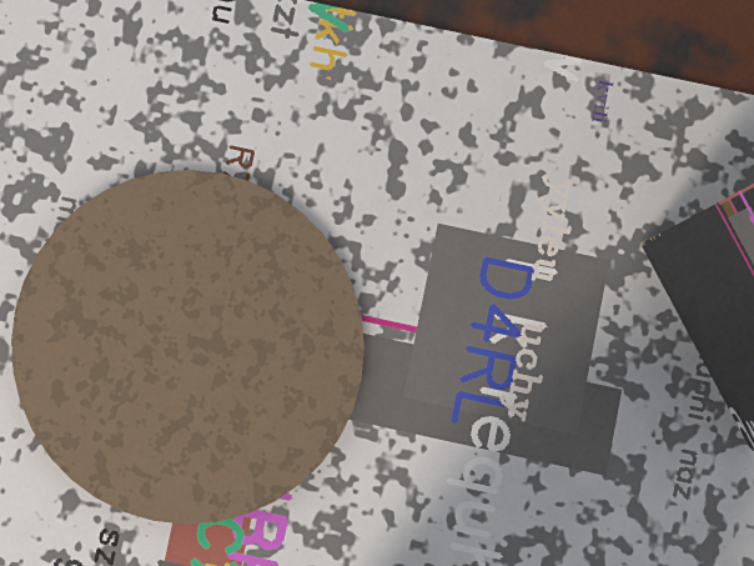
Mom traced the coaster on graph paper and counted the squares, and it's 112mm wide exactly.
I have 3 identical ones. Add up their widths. It works out to 336mm.
